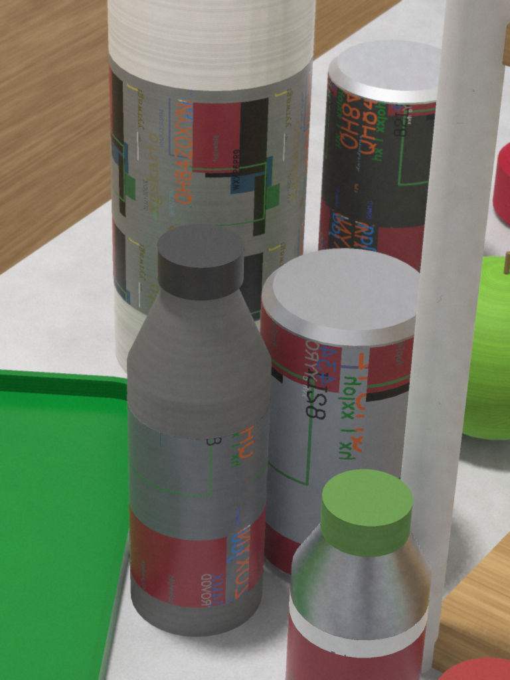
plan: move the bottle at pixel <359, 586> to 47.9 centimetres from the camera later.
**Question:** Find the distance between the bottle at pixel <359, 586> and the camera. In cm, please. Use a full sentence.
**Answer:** The range from the camera to the bottle at pixel <359, 586> is 55.8 centimetres.

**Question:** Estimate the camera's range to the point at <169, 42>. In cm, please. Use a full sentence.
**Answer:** The depth of the point at <169, 42> is 68.7 centimetres.

